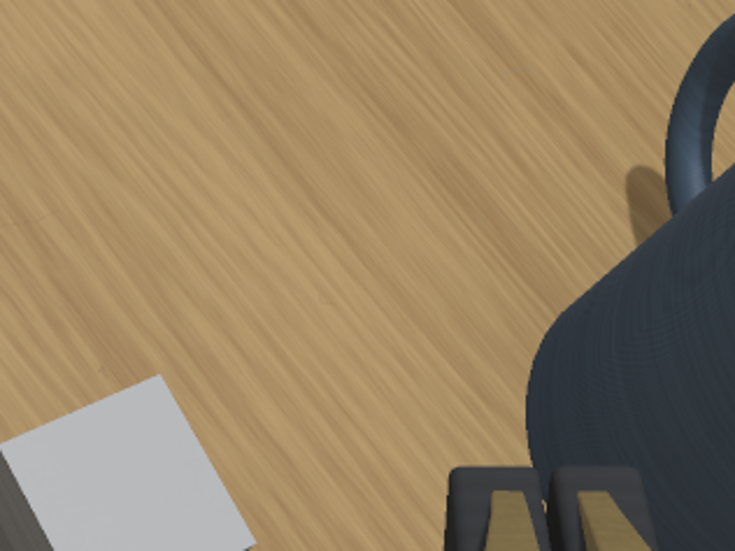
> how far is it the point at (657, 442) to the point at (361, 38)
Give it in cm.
Roughly 11.6cm.
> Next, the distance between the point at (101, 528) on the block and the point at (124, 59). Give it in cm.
Just about 11.5cm.
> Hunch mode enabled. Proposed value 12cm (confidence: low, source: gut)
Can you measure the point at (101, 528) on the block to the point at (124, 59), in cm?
Around 11.5cm, point to point.
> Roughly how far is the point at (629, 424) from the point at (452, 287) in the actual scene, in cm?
5.5cm or so.
